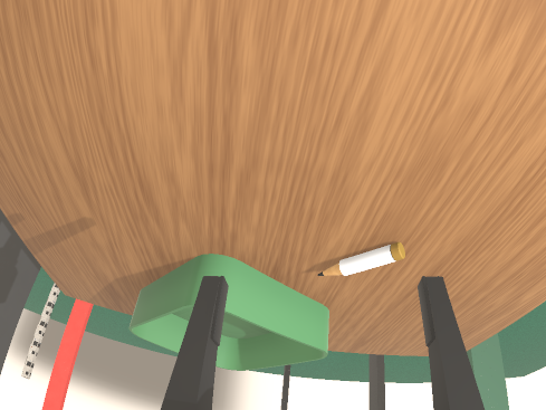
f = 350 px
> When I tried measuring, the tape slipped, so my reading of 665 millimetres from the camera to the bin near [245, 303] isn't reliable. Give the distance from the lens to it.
In camera coordinates, the bin near [245, 303] has a depth of 326 millimetres.
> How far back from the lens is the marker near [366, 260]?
The marker near [366, 260] has a depth from the camera of 295 millimetres.
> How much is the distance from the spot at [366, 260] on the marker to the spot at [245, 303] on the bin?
The straight-line distance between the spot at [366, 260] on the marker and the spot at [245, 303] on the bin is 121 millimetres.
